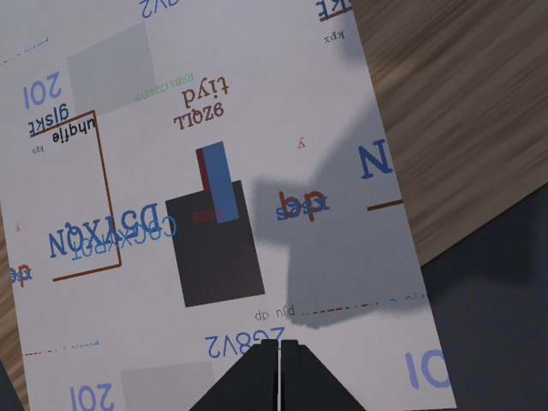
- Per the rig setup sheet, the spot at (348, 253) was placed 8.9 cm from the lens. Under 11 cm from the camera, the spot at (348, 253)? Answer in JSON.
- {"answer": true}
